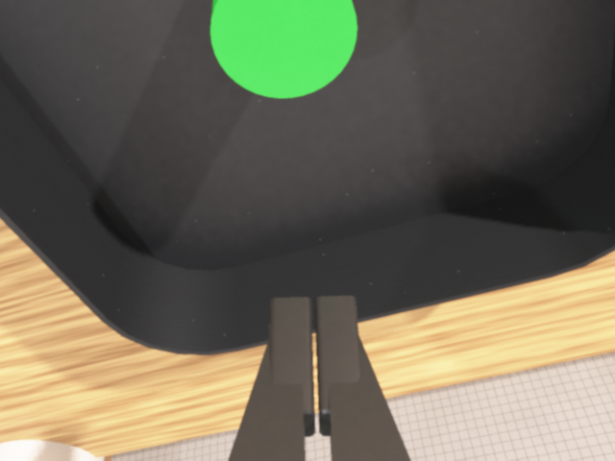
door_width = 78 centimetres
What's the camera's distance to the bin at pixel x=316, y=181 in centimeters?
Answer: 25.5 centimetres
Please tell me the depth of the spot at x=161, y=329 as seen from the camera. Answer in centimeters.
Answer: 26 centimetres
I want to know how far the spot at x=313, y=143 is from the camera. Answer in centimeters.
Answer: 24.1 centimetres
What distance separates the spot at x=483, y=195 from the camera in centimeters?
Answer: 26.9 centimetres
